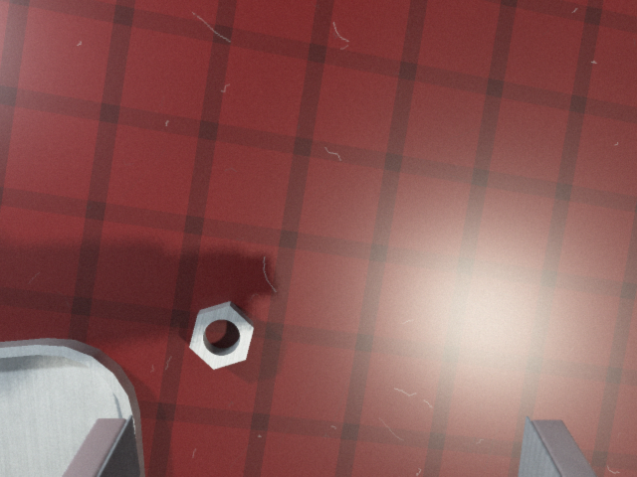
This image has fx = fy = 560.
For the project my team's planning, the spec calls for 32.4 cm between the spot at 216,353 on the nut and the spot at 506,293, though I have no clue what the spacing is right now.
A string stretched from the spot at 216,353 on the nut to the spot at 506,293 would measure 14.5 cm.
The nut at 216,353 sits 25.5 cm from the camera.
